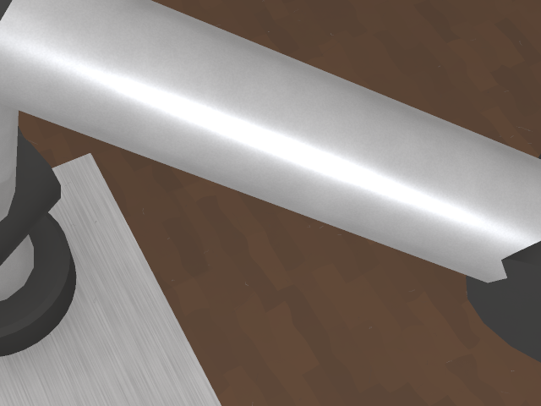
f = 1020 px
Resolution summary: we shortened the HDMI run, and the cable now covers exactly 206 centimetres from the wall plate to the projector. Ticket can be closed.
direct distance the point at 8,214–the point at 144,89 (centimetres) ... 21
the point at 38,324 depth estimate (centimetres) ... 64
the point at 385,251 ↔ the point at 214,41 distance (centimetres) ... 119
